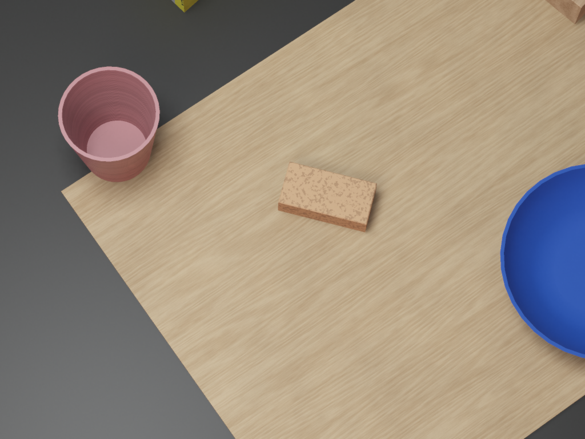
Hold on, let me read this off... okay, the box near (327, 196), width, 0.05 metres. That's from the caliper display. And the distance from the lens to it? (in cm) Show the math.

Real size ≈ 5.0 cm (from the question)
Edge pixels: (321, 220), (332, 173)
Apparent size = √((332 − 321)² + (220 − 173)²) = 48 px
Focal length ≈ 1830 px
Distance = focal length × real size ÷ apparent size = 1830 × 5.0 ÷ 48 = 190.6 cm
